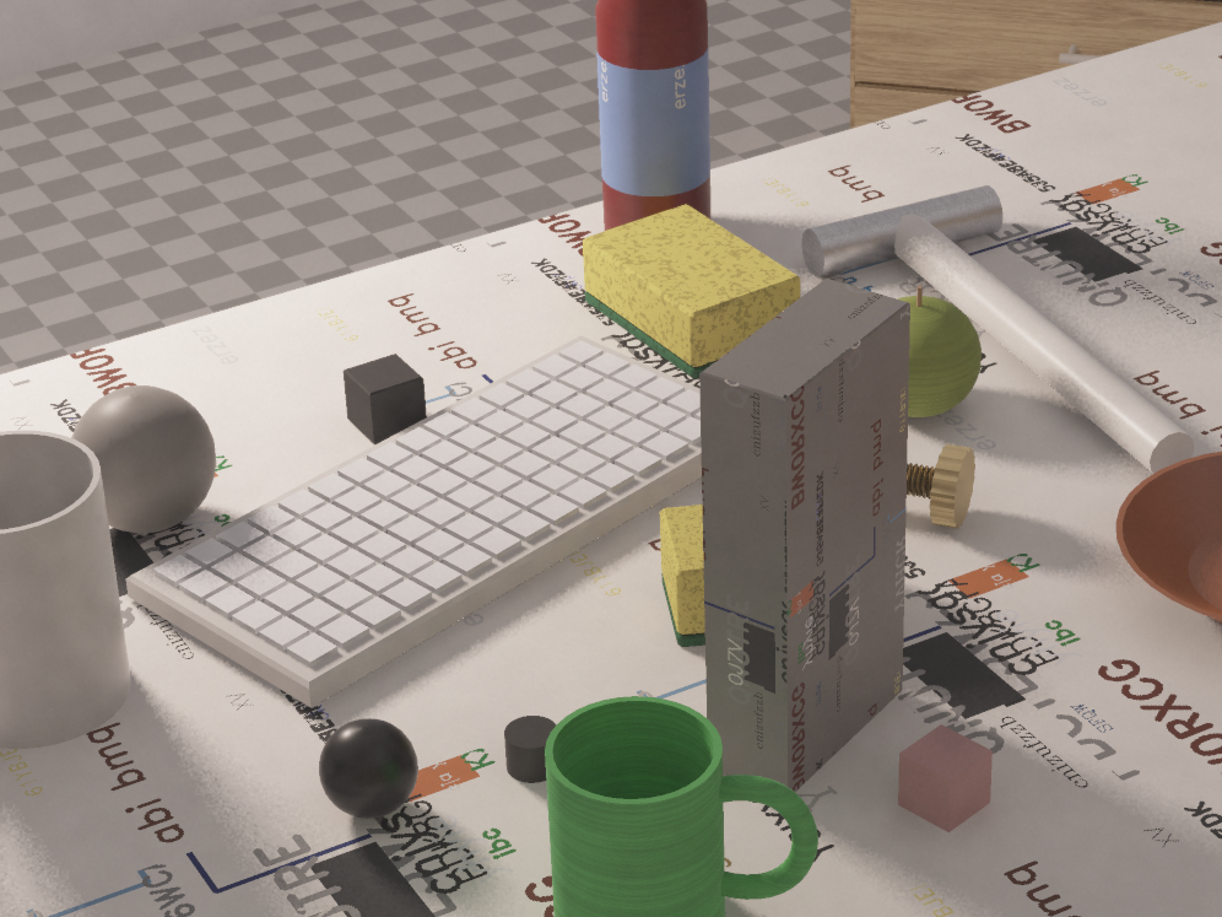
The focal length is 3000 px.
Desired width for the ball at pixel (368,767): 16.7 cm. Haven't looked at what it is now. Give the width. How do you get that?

Distance from the camera ≈ 123.3 cm
Opposite edges: (319, 768), (417, 768)
Size in pixels = 417 − 319 = 98 px
True size = distance from the camera × size in pixels ÷ focal length = 123.3 × 98 ÷ 3000 = 4.0 cm
